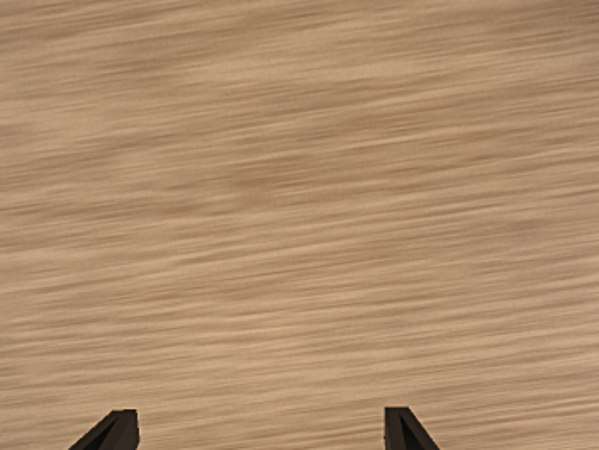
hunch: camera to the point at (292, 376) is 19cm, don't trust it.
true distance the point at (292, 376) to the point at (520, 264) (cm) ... 6
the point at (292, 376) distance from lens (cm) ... 17
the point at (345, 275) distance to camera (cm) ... 16
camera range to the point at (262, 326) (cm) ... 17
